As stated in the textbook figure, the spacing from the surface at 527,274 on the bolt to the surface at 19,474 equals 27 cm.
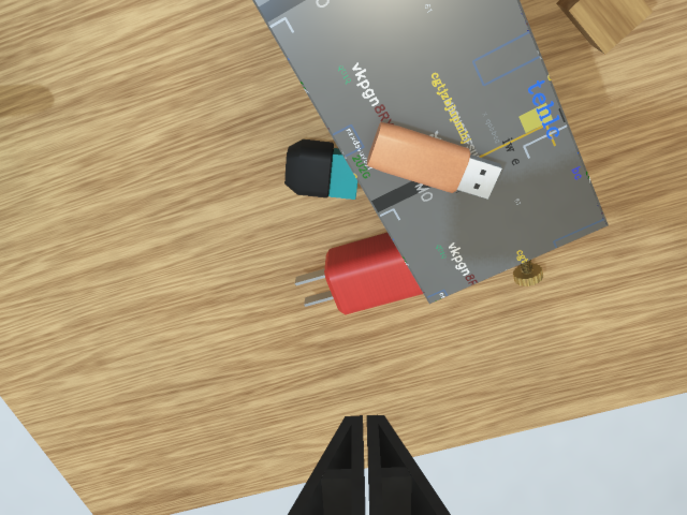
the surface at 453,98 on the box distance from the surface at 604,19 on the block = 7 cm
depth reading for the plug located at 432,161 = 17 cm
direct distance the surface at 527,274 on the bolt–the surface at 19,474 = 27 cm
